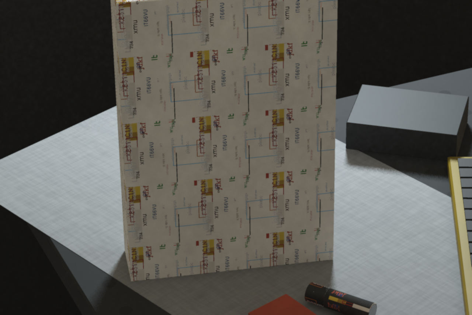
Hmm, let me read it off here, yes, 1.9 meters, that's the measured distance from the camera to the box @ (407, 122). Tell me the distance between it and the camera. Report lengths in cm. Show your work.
Distance ≈ 190.0 cm (as stated)
Answer: 190.0 cm
